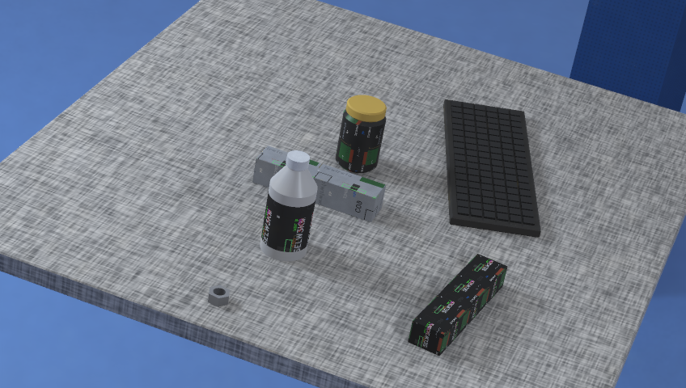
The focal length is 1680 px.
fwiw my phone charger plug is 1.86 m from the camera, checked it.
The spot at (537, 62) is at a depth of 4.85 m.
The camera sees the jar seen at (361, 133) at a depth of 2.43 m.
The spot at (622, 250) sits 2.4 m from the camera.
